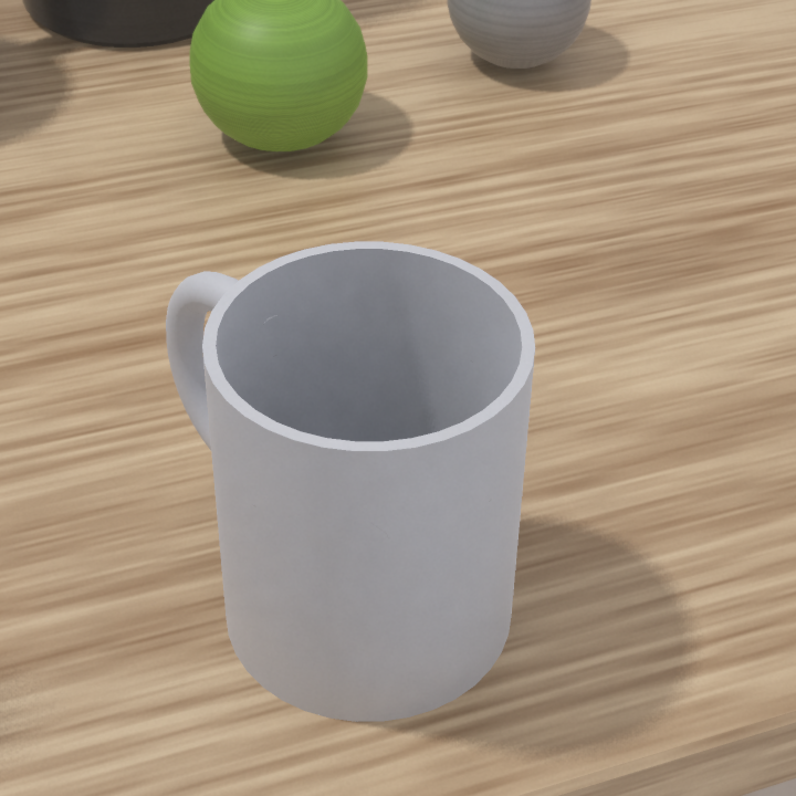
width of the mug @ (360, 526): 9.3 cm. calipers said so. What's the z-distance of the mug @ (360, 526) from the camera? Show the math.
True size: about 9.3 cm (your figure)
Endpoints: (217, 513), (526, 446)
Apparent size = sqrt((526 - 217)^2 + (513 - 446)^2) = 316 px
Focal length: about 1600 px
Distance = focal length * true size / apparent size = 1600 * 9.3 / 316 = 47.1 cm
